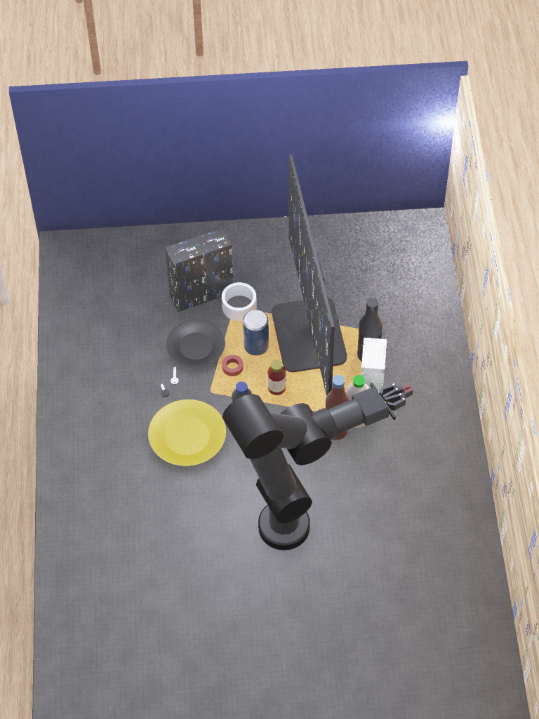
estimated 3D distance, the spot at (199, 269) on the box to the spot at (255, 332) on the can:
0.23m.
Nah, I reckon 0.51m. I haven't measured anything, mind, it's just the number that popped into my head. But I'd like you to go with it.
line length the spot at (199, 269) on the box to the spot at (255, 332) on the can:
0.23m.
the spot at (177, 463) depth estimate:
4.03m.
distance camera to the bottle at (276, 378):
4.1m.
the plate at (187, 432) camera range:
4.1m.
